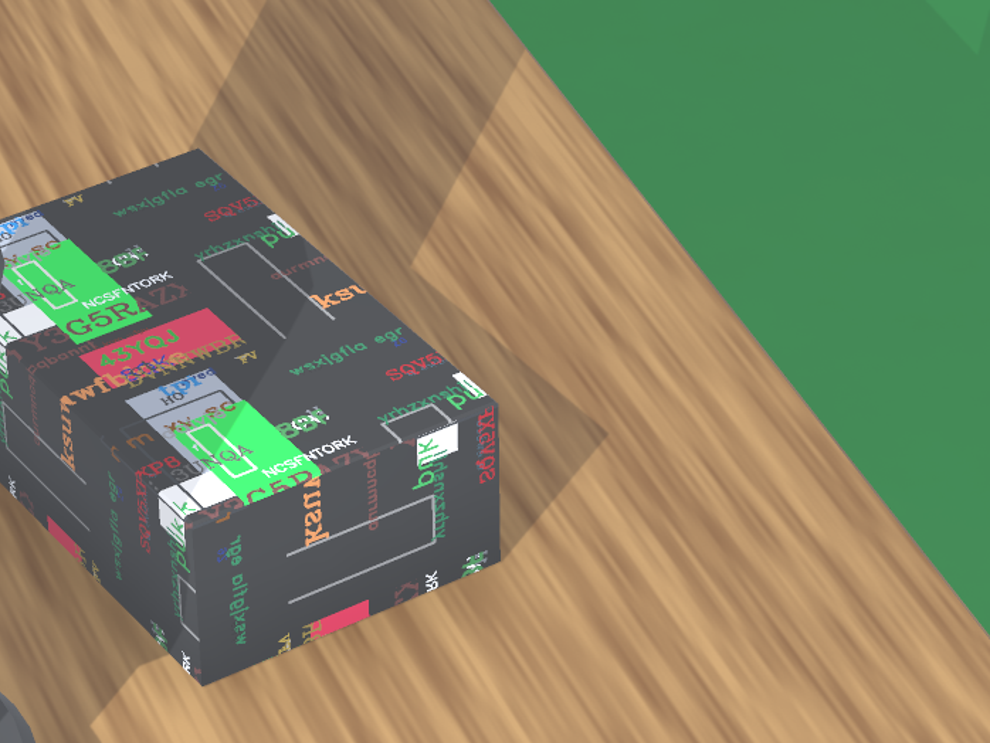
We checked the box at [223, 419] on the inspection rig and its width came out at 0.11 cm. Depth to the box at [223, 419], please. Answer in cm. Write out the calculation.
0.11 cm can't be right, so I'll go by the picture.
True span ≈ 11.2 cm
Edges: (78, 559), (355, 283)
Span in the image = sqrt((355 - 78)^2 + (559 - 283)^2) = 391 px
Focal length ≈ 4480 px
Distance = focal length * true span / span in the image = 4480 * 11.2 / 391 = 128.3 cm
